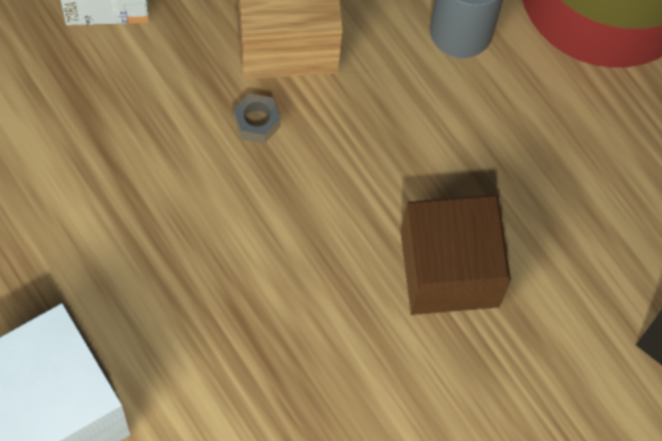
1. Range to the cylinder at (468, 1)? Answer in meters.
About 0.752 metres from the camera.
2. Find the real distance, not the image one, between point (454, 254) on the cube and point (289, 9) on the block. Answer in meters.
Somewhere around 0.135 metres.
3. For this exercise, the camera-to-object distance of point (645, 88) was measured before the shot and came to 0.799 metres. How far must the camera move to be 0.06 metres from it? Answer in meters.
It works out to 0.739 metres.
